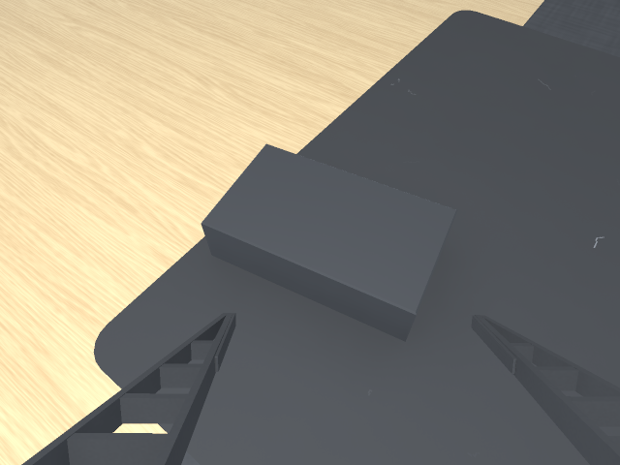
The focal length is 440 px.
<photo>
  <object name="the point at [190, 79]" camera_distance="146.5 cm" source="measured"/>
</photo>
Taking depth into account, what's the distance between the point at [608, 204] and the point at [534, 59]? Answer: 16 cm
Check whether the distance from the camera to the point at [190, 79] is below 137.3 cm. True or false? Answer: false
